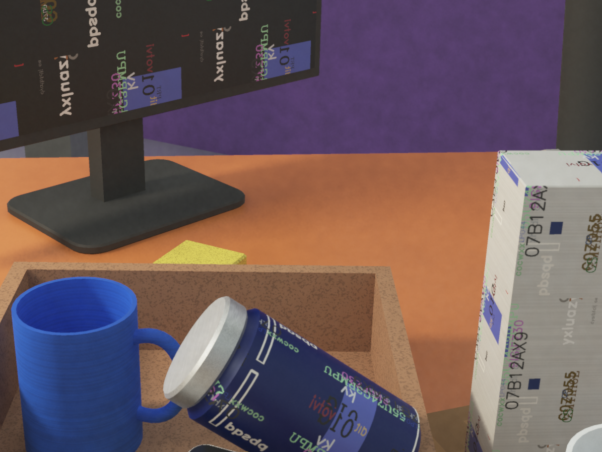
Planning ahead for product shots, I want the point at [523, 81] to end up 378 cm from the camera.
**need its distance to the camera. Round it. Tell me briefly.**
Depth: 304 cm.

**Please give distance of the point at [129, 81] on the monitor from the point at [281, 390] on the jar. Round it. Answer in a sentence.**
I'd say 58 cm.

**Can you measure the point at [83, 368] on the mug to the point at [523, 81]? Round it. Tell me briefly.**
260 cm or so.

